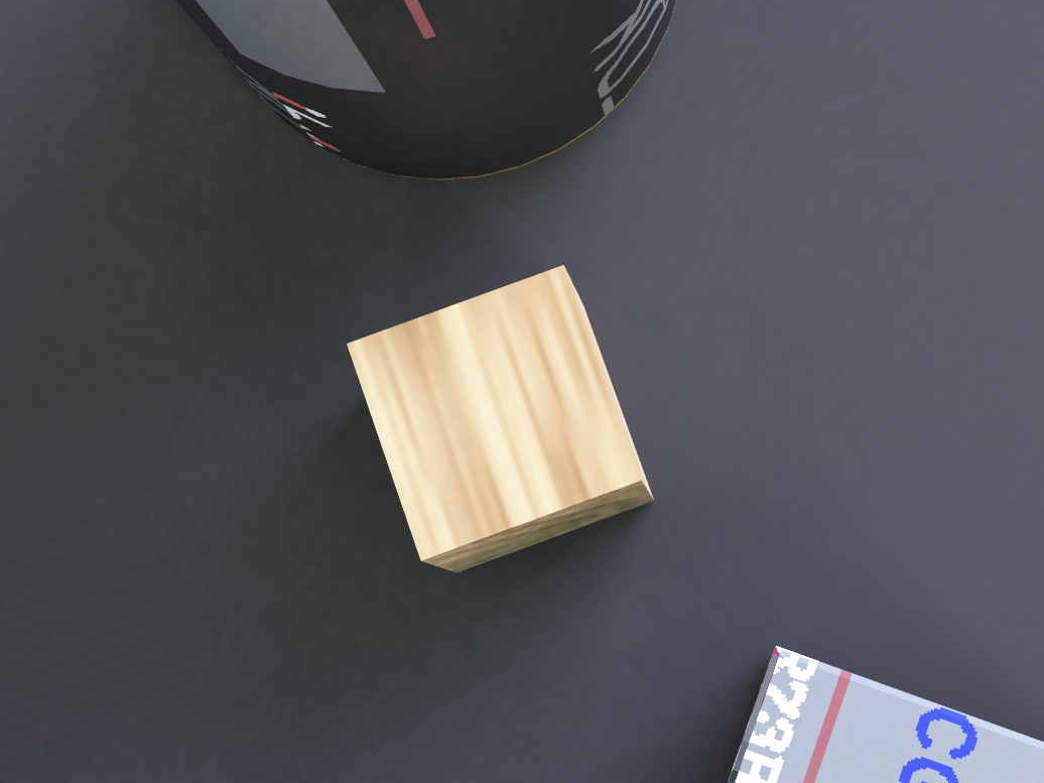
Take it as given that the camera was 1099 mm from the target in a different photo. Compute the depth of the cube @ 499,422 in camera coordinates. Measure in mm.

246

